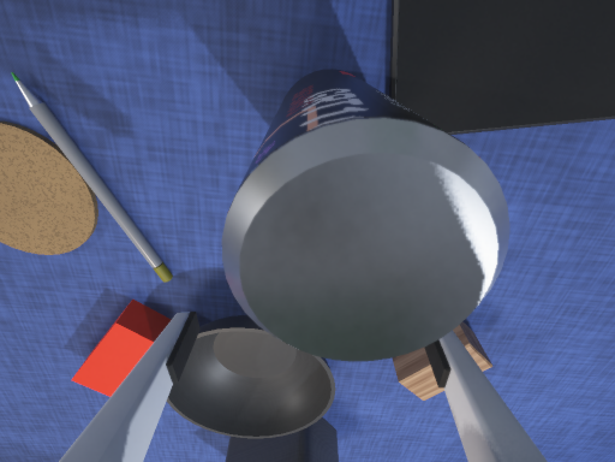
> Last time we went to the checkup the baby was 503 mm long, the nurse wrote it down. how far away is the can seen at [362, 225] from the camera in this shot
52 mm
